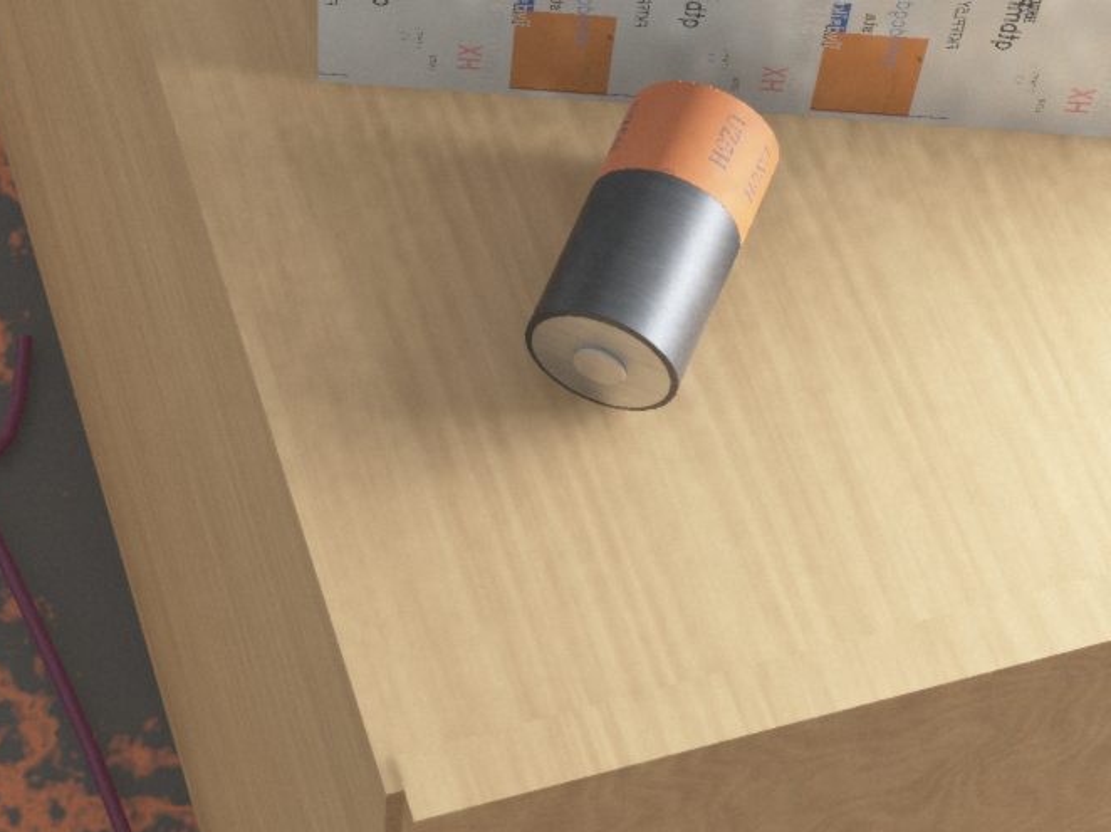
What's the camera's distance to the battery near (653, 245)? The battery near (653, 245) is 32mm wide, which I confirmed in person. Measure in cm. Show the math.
Physical size = 3.2 cm (from the question)
Edge pixels: (581, 211), (726, 278)
Size in the image = √((726 − 581)² + (278 − 211)²) = 160 px
Focal length ≈ 3260 px
Depth = focal length × physical size ÷ size in the image = 3260 × 3.2 ÷ 160 = 65.2 cm
